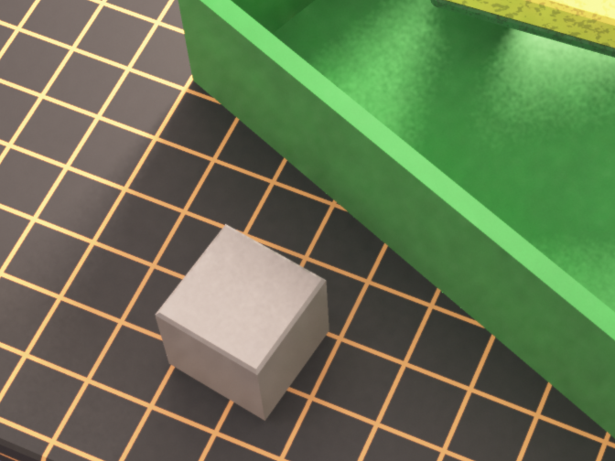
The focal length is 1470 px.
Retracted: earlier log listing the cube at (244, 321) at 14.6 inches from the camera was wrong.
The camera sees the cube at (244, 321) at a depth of 23.1 inches.
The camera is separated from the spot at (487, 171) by 26.4 inches.
